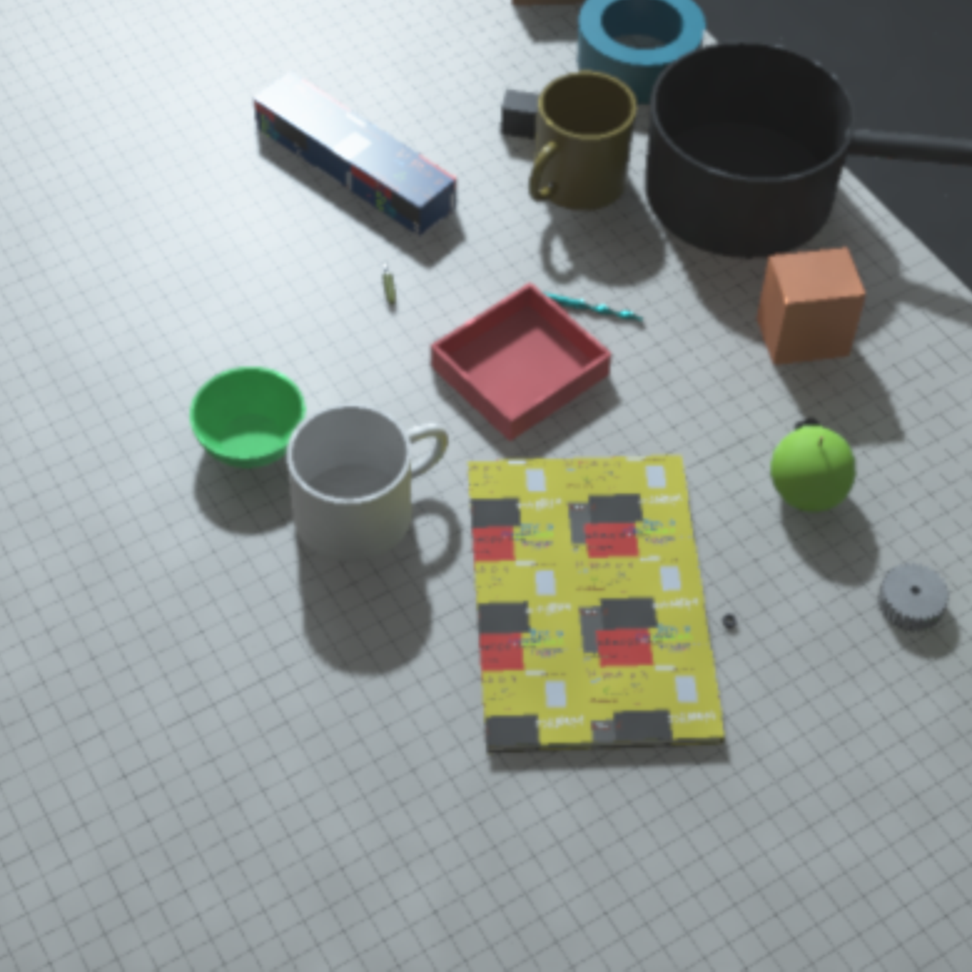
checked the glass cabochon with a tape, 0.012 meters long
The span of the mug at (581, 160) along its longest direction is 0.12 meters.
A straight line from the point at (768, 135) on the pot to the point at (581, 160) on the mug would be 0.2 meters long.
